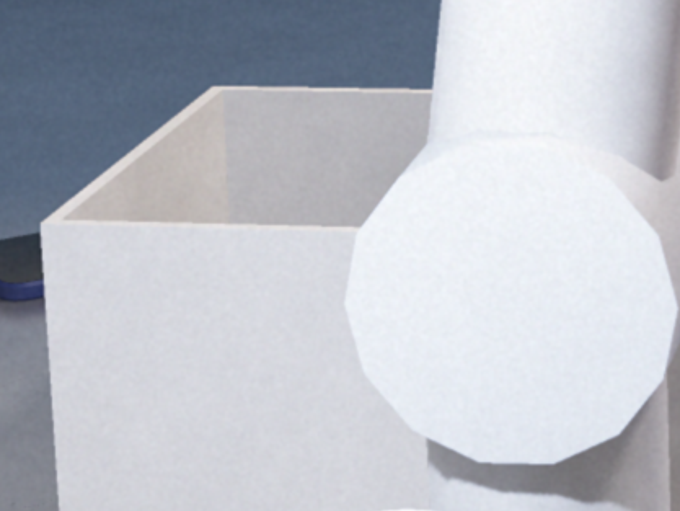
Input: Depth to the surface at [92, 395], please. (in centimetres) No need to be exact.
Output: 119
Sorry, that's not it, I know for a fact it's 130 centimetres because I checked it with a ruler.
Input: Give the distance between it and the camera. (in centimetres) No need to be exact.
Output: 130
